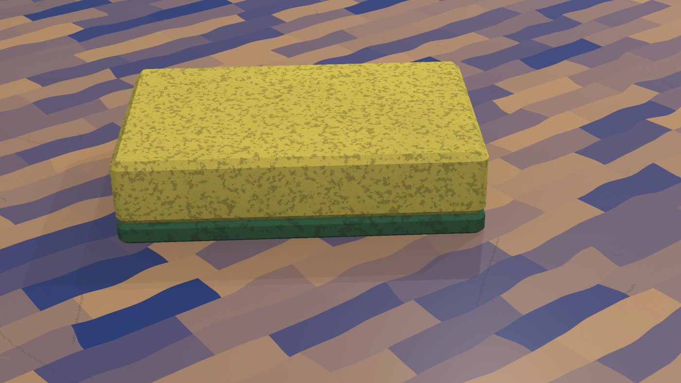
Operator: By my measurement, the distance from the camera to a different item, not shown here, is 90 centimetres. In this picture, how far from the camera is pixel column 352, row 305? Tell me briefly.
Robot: Depth: 28.4 centimetres.
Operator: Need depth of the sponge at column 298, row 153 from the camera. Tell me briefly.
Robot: 30.2 centimetres or so.
